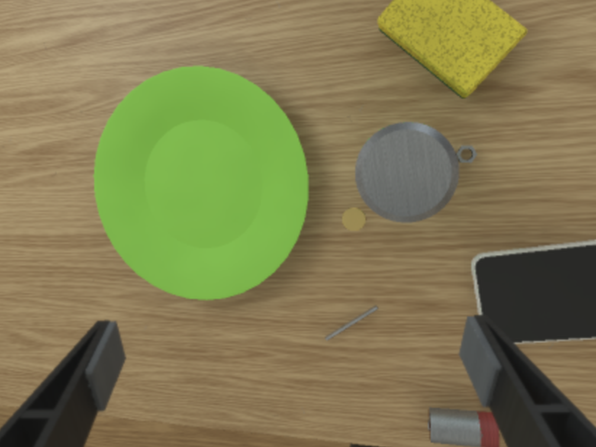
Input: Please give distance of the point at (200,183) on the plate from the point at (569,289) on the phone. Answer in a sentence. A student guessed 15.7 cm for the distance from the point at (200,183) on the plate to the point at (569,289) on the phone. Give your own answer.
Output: Between the point at (200,183) on the plate and the point at (569,289) on the phone, the distance is 30.7 cm.
